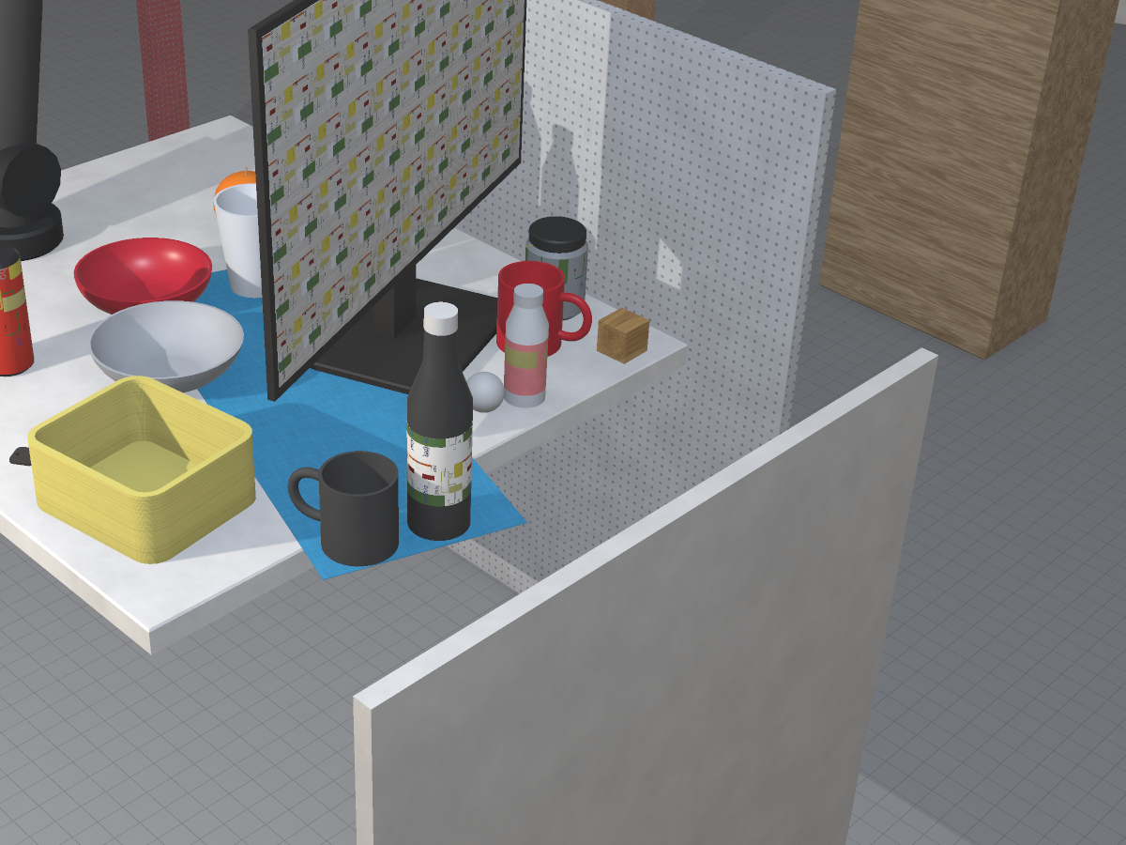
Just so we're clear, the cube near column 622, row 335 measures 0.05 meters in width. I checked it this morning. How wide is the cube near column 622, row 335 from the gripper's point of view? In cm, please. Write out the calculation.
Actual size ≈ 5.0 cm (your figure)
No estimate is needed, so the answer is 5.0 cm.
